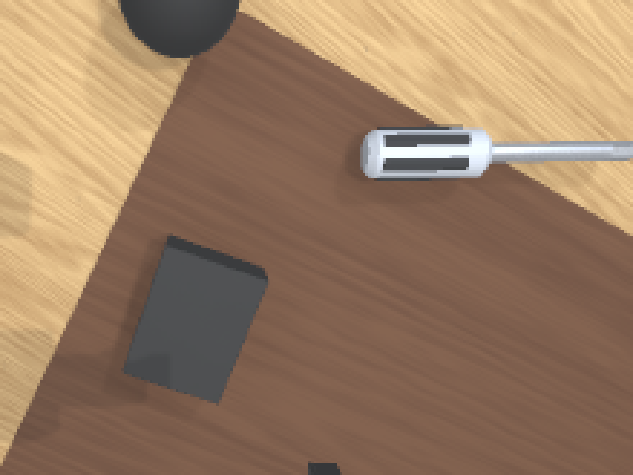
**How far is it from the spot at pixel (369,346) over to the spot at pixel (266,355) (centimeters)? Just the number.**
4.7

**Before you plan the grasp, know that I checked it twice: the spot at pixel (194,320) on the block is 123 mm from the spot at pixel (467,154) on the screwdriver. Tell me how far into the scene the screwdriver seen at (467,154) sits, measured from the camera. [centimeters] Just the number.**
24.3

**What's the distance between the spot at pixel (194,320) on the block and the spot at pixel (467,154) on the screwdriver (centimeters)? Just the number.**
12.3

